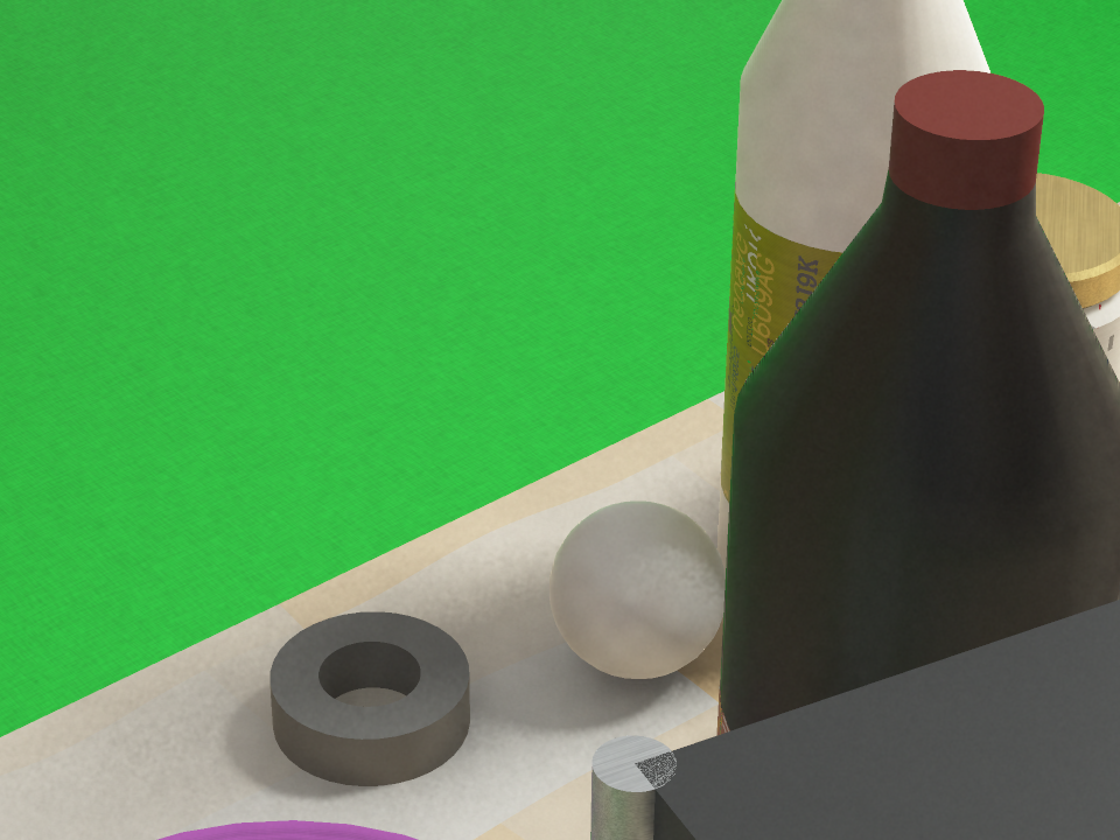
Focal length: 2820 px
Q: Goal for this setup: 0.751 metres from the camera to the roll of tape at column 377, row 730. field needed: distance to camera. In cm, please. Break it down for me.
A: True size ≈ 6.1 cm
Opposite edges: (271, 698), (469, 698)
Apparent size = 469 − 271 = 198 px
Depth = focal length × true size ÷ apparent size = 2820 × 6.1 ÷ 198 = 86.9 cm
